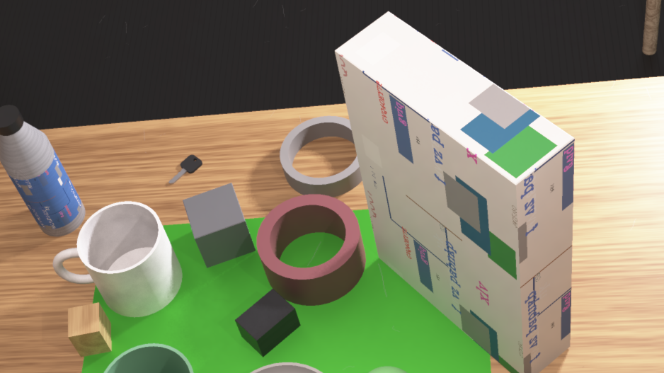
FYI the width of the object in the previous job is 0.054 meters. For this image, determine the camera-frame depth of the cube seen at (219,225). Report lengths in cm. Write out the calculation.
Actual size: about 5.4 cm
Edge pixels: (193, 234), (243, 216)
Apparent size = sqrt((243 - 193)^2 + (234 - 216)^2) = 53 px
Focal length: about 1160 px
Distance = focal length * actual size / apparent size = 1160 * 5.4 / 53 = 118.2 cm
